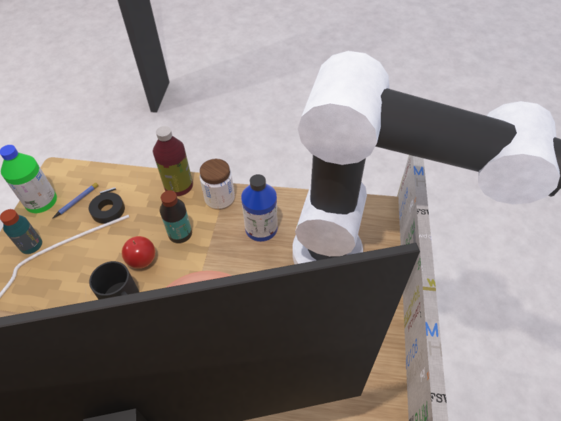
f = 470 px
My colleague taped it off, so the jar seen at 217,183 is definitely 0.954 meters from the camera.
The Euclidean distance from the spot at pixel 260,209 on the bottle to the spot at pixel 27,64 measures 2.586 meters.
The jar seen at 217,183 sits 0.954 meters from the camera.
